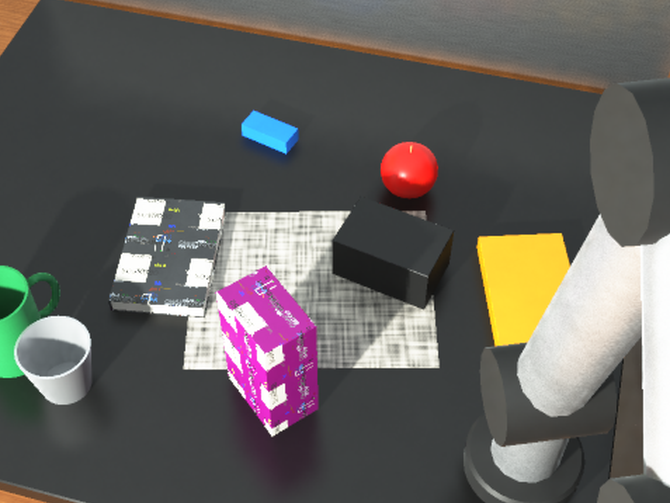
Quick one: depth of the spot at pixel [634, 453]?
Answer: 165.6 cm from the camera.
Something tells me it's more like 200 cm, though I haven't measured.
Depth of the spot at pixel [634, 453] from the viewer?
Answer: Depth: 165.6 cm.
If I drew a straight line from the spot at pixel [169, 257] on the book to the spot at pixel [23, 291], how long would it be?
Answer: Around 19.1 cm, point to point.
